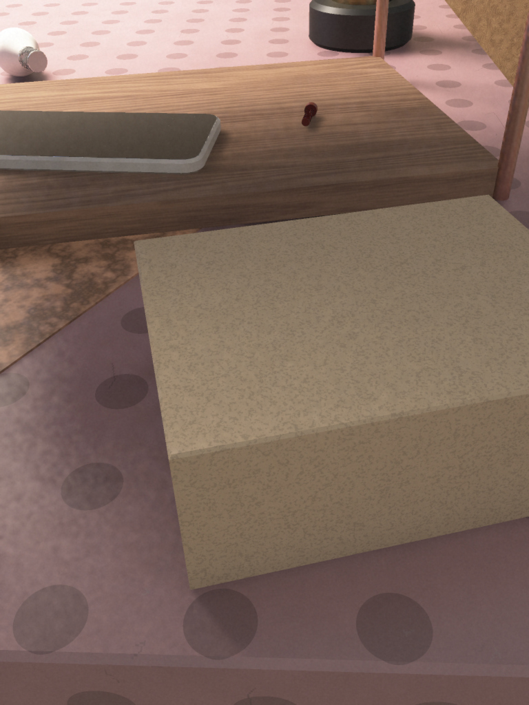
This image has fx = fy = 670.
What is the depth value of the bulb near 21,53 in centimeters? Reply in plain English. Along the camera's viewing axis, the bulb near 21,53 is 53 cm out.
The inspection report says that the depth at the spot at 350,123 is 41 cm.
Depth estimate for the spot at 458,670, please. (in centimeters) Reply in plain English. Along the camera's viewing axis, the spot at 458,670 is 17 cm out.
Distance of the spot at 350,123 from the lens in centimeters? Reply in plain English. The z-distance from the camera to the spot at 350,123 is 41 cm.
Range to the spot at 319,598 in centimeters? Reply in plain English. Along the camera's viewing axis, the spot at 319,598 is 18 cm out.
